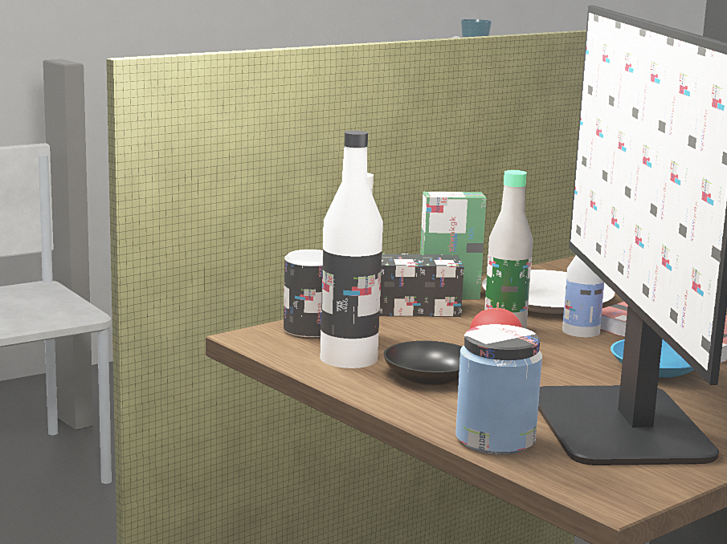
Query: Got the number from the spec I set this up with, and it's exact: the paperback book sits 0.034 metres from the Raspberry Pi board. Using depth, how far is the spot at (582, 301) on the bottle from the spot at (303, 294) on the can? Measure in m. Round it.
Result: approx. 0.4 metres
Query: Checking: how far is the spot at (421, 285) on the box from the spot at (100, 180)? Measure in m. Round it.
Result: approx. 2.5 metres
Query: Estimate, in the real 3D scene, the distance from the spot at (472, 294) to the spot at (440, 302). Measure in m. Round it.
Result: approx. 0.1 metres
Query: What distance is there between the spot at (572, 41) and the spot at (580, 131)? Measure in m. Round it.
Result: approx. 0.8 metres
